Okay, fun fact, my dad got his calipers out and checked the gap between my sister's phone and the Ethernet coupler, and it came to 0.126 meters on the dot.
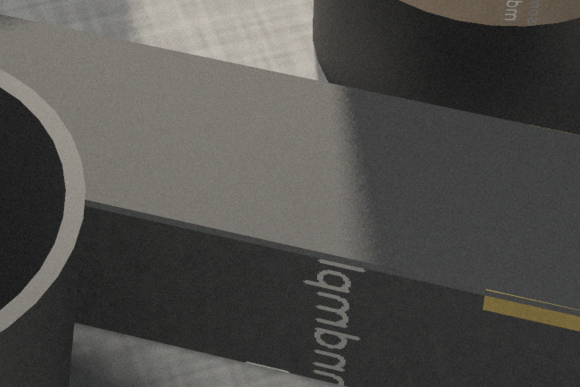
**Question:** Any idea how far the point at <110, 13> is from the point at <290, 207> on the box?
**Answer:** 0.105 meters

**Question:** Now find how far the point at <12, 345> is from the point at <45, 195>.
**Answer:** 0.036 meters

